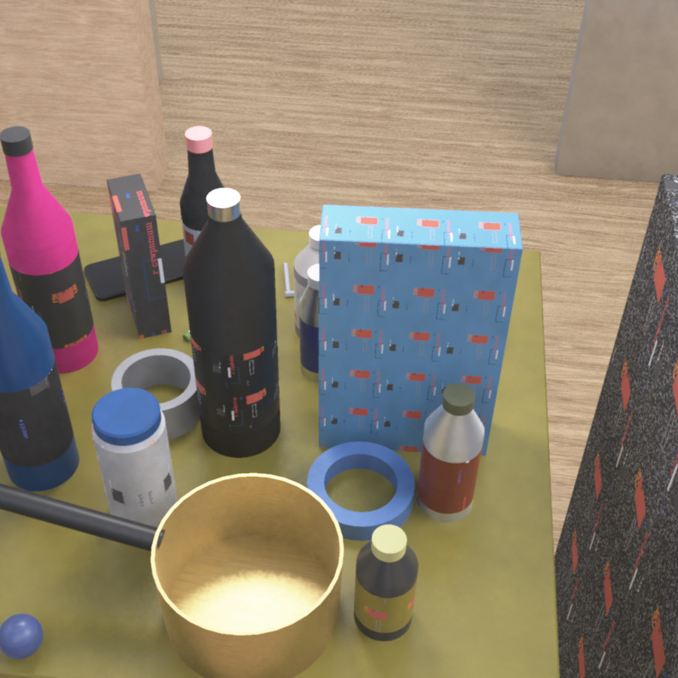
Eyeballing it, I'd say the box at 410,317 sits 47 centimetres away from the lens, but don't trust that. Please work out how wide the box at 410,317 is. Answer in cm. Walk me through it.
Distance ~ 96.4 cm
Opposite edges: (319, 326), (507, 334)
Apparent span = sqrt((507 - 319)**2 + (334 - 326)**2) = 188 px
Focal length ~ 1000 px
Actual span = distance * apparent span / focal length = 96.4 * 188 / 1000 = 18.1 cm
